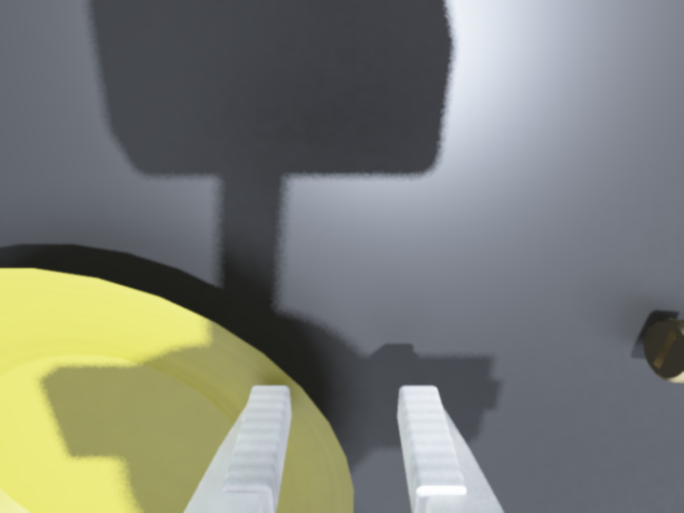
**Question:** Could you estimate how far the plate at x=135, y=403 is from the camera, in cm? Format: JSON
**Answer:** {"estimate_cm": 11.2}

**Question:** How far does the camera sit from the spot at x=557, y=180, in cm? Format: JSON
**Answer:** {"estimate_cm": 9.1}

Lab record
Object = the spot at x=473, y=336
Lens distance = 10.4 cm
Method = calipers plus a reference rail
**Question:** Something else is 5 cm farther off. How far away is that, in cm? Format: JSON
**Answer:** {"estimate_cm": 15.4}

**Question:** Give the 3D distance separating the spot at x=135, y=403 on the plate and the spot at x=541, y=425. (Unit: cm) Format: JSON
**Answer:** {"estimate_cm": 11.2}

